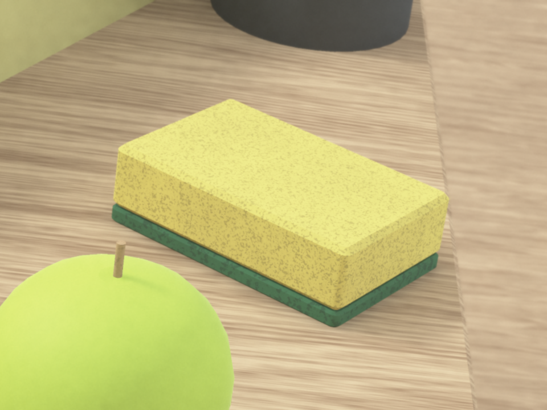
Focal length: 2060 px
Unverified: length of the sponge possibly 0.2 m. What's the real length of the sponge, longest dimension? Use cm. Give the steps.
Distance ≈ 69.8 cm
Endpoints: (124, 144), (423, 275)
Span in pixels = √((423 − 124)² + (275 − 144)²) = 326 px
Real span = distance × span in pixels / focal length = 69.8 × 326 / 2060 = 11.0 cm
